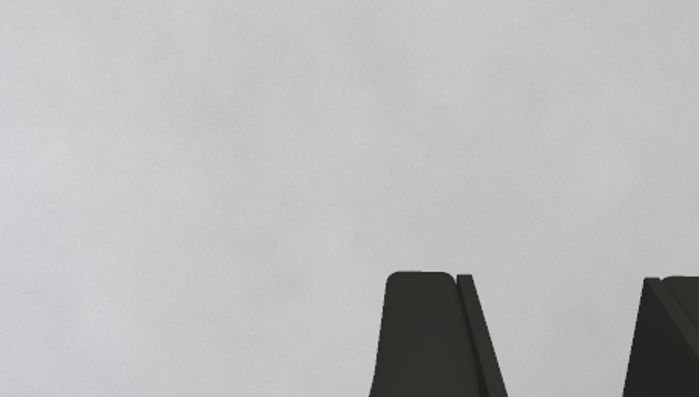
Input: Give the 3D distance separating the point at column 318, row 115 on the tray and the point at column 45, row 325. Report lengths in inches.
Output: roughly 3.5 inches
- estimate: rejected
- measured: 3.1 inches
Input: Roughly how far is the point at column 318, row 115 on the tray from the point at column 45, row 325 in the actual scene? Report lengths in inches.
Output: 3.1 inches
